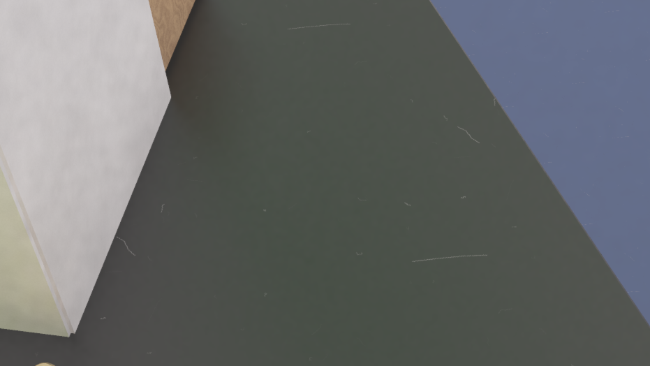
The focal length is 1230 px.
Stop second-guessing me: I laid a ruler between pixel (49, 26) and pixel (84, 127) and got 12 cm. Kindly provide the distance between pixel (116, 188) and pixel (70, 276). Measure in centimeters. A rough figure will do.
Measured in 3D, the distance from pixel (116, 188) to pixel (70, 276) is 12 cm.

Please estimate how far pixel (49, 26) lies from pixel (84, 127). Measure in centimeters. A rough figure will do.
A string stretched from pixel (49, 26) to pixel (84, 127) would measure 12 cm.

